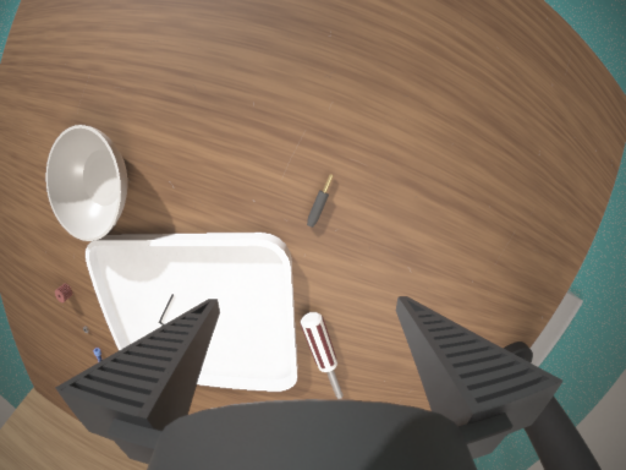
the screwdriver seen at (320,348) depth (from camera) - 29.4 centimeters
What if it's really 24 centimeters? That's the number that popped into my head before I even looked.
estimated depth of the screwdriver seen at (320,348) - 29.4 centimeters
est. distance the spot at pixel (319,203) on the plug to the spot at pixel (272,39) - 16.1 centimeters
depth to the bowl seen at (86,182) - 25 centimeters
